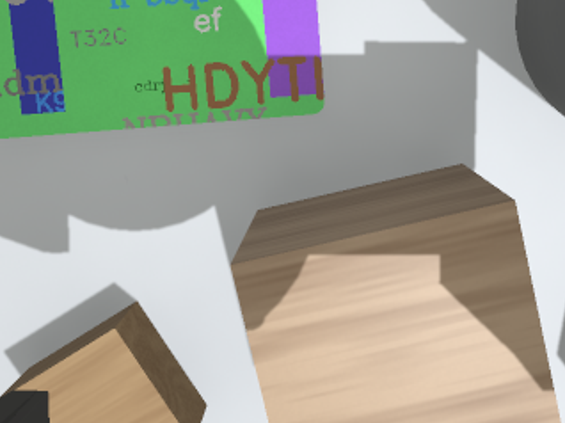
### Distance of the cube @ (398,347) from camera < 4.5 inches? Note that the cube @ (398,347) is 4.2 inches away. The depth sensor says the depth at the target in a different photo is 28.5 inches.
Yes

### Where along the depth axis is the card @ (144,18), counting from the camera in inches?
5.5 inches

